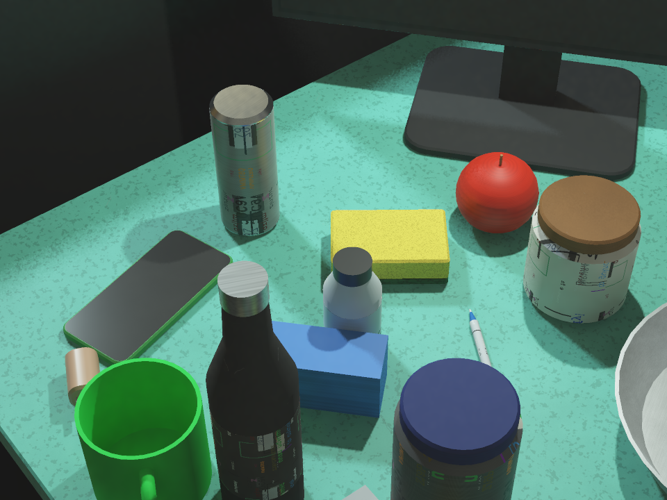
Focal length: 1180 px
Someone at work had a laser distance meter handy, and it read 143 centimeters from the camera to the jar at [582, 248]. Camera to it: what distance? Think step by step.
Depth = 143.0 cm (given)
Answer: 143.0 cm
